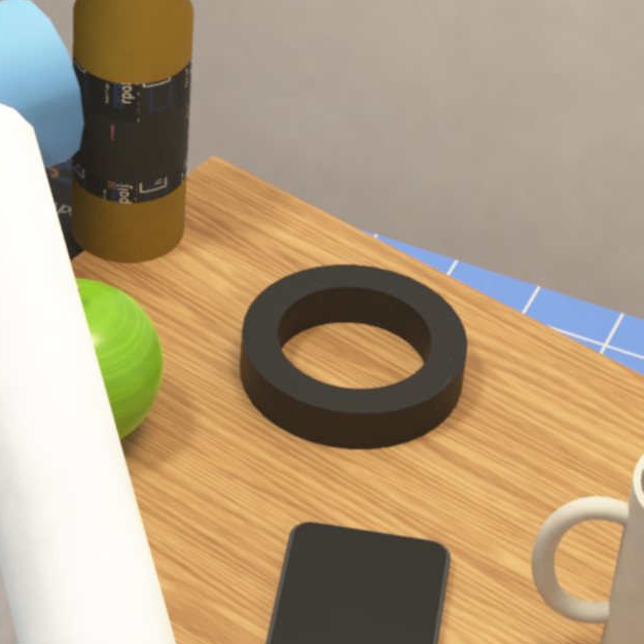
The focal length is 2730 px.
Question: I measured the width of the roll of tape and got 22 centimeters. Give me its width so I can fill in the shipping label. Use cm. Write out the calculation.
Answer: Physical size = 22.0 cm (your figure)
No estimate is needed, so the answer is 22.0 cm.
